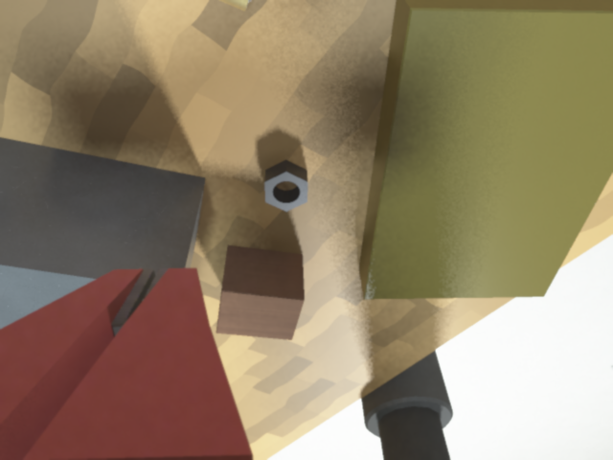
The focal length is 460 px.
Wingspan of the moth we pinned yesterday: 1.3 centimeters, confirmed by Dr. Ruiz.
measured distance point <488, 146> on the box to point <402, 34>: 7.6 centimeters
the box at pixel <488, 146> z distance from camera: 24 centimeters
